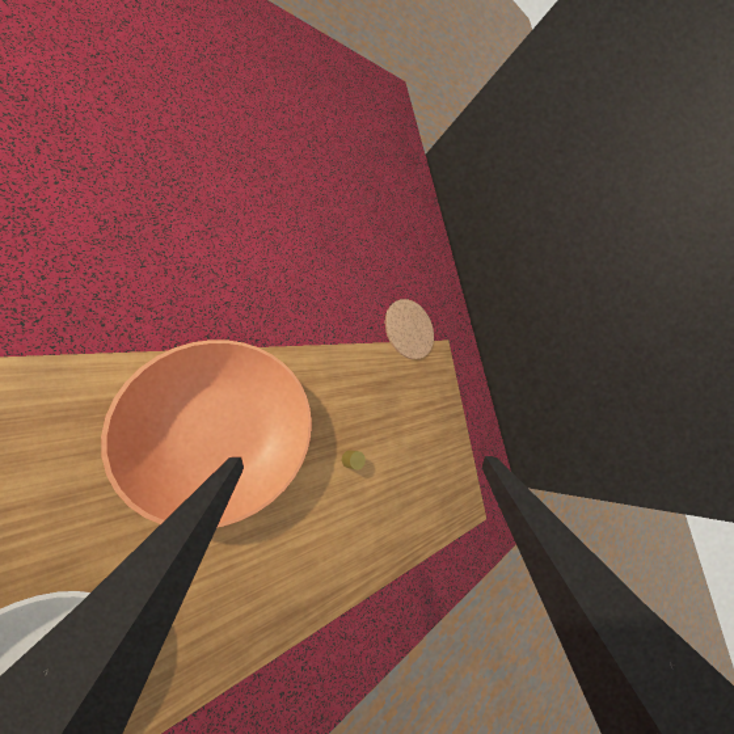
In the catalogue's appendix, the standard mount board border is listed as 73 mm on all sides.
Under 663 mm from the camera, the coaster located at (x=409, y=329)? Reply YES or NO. YES
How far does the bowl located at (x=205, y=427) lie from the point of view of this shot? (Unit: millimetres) 260 mm
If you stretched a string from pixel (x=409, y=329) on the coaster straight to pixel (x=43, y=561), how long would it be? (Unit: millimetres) 425 mm
